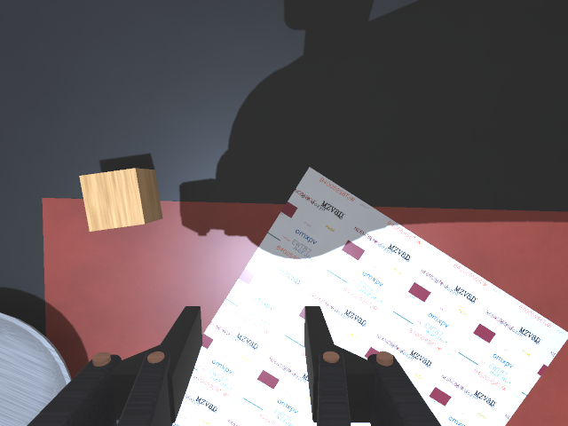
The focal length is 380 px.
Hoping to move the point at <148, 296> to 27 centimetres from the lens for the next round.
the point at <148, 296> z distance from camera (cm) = 25.3
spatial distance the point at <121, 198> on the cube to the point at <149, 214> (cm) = 1.9
